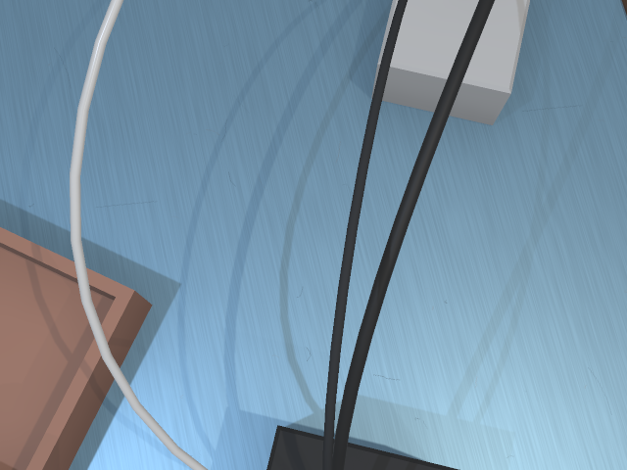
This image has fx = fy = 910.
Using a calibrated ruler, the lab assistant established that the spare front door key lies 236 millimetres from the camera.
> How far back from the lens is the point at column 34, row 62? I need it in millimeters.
579 millimetres
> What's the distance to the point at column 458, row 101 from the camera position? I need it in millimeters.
544 millimetres
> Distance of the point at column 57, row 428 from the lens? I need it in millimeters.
475 millimetres
